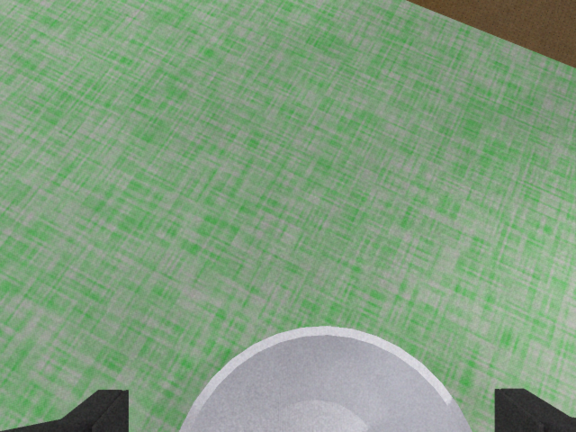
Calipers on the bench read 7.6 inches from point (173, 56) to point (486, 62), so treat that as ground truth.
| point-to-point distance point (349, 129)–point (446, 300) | 4.3 inches |
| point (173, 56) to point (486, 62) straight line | 7.6 inches |
